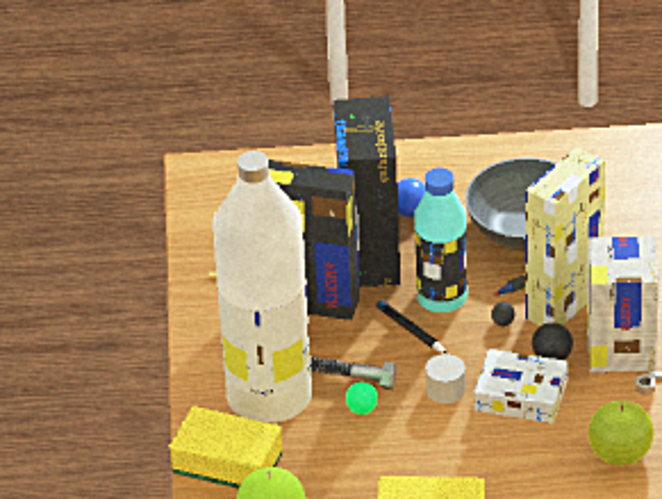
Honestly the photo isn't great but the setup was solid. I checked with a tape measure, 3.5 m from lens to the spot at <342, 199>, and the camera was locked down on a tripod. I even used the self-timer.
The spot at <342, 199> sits 3.5 m from the camera.
